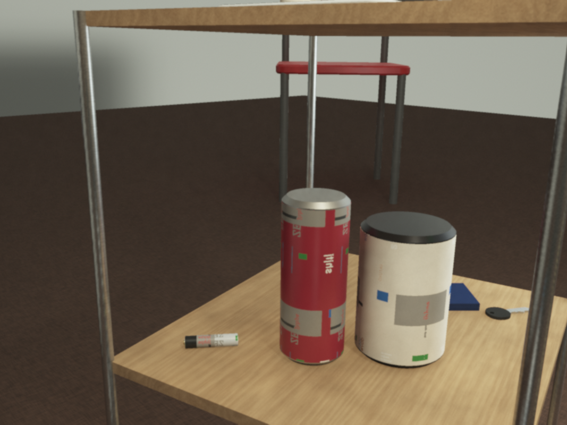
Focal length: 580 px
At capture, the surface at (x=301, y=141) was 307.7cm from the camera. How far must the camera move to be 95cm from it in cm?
212.7cm.
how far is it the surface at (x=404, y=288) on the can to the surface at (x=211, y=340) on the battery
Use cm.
15.5cm.
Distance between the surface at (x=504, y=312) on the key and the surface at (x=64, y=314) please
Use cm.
83.5cm.
